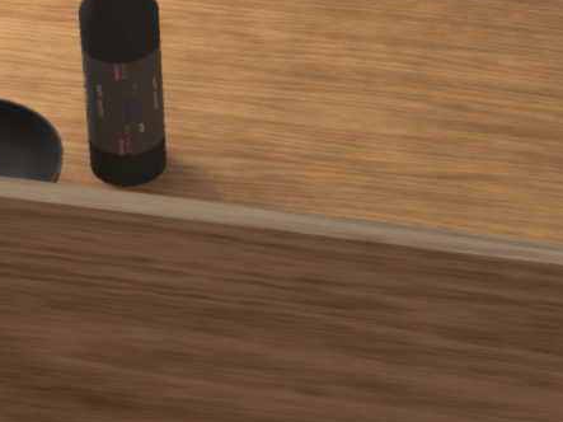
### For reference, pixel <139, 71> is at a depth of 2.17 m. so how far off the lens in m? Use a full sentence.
Pixel <139, 71> has a depth from the camera of 2.17 m.

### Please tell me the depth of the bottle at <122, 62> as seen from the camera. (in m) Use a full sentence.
In camera coordinates, the bottle at <122, 62> has a depth of 2.16 m.

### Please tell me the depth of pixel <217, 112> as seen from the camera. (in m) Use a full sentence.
Pixel <217, 112> is at a depth of 2.33 m.

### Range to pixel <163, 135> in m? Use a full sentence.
The depth at pixel <163, 135> is 2.24 m.

